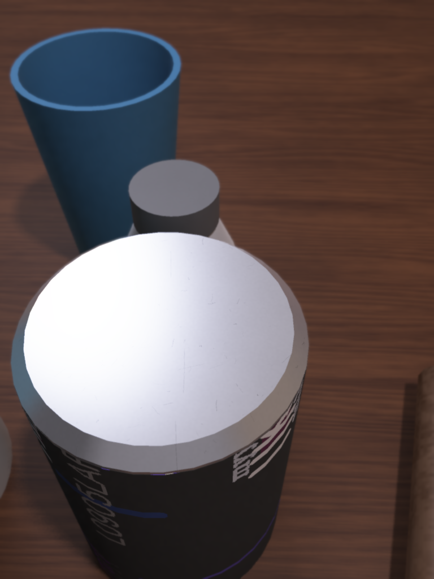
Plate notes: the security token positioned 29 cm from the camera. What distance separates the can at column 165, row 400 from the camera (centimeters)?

12.8 cm

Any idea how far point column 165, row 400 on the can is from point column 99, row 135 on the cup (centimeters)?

13.4 cm

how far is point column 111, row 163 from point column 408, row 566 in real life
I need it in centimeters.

18.6 cm

